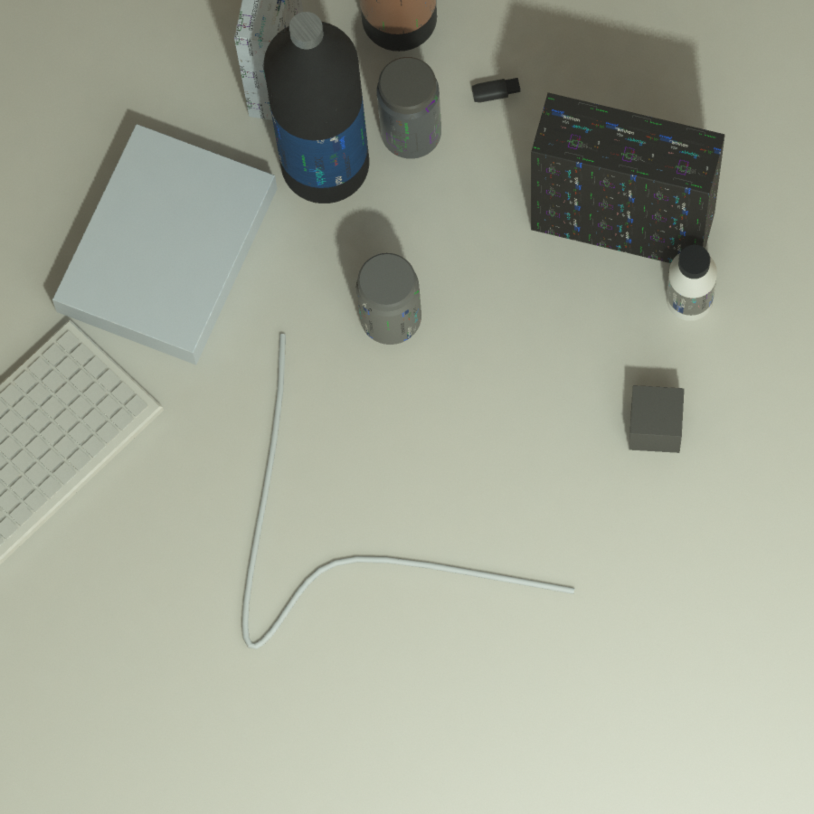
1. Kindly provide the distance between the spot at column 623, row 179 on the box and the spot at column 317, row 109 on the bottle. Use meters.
0.29m.
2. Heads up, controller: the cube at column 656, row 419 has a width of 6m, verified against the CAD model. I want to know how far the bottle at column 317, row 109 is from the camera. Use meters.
3.2m.
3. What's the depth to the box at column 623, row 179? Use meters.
3.23m.
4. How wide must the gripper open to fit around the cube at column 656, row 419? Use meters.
About 0.05m, going by the photo. Is 6m a typo?
